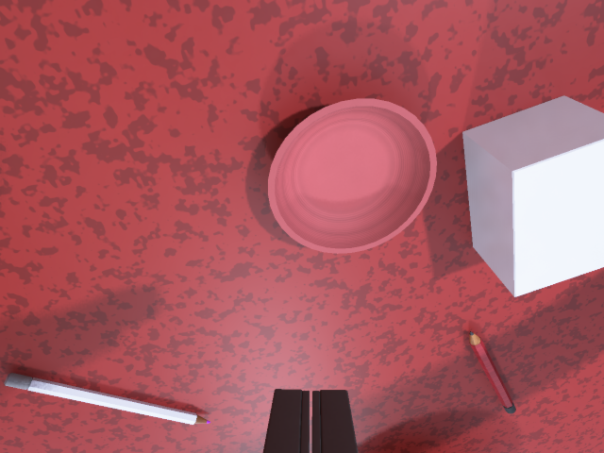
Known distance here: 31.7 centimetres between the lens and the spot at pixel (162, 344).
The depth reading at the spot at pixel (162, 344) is 31.7 centimetres.
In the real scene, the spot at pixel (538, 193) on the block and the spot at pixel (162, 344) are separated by 26.6 centimetres, point to point.
